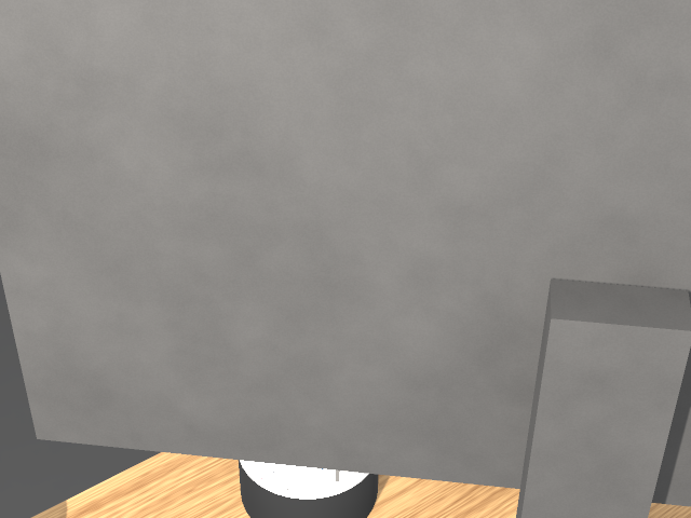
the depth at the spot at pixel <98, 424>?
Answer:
About 57.5 cm
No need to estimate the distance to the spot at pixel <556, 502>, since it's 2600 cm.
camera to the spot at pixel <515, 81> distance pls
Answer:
About 43.2 cm
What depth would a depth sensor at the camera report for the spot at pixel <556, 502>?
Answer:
About 52.7 cm, going by the photo. Is 2600 cm a typo?
